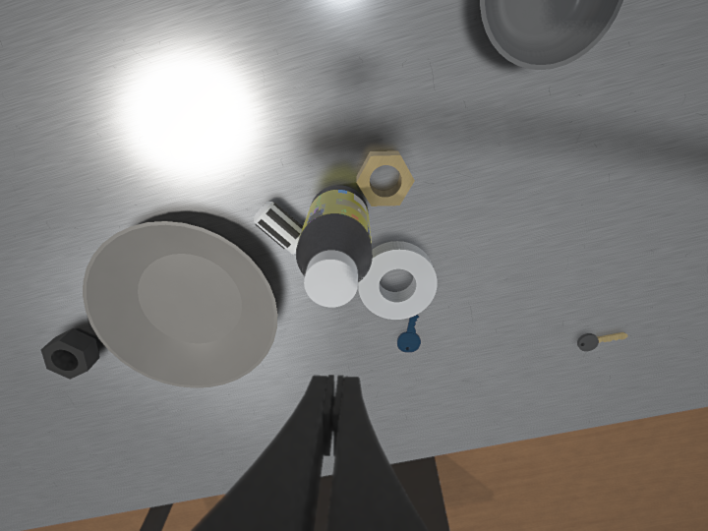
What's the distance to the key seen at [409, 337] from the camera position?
39.5 cm or so.
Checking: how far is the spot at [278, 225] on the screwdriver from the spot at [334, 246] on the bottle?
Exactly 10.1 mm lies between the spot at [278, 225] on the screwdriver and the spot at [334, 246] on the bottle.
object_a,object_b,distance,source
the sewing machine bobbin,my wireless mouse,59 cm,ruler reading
About 10.1 cm, going by the photo. Is 10.1 mm a typo?
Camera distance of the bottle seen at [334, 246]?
About 24.2 cm from the camera.
